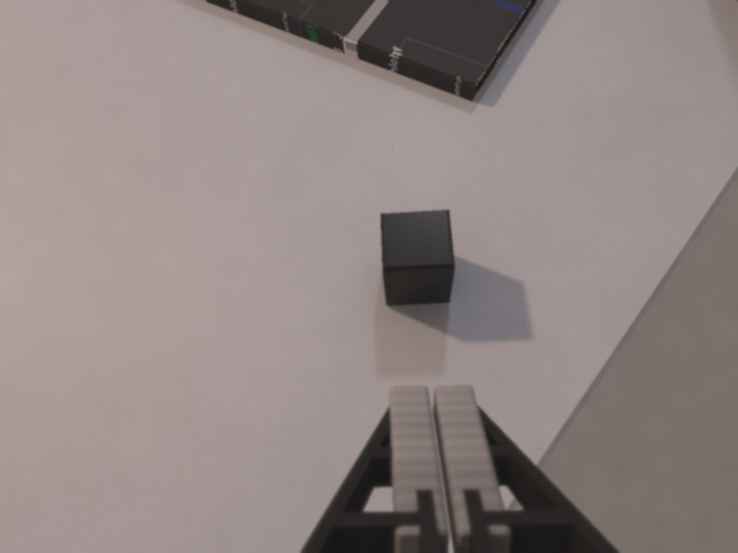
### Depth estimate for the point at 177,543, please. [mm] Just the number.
169

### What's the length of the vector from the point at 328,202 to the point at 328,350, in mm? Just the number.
62

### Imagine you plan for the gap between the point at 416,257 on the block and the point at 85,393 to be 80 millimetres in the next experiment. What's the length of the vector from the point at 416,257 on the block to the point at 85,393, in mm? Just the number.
125

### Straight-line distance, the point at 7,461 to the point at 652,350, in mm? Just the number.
1114

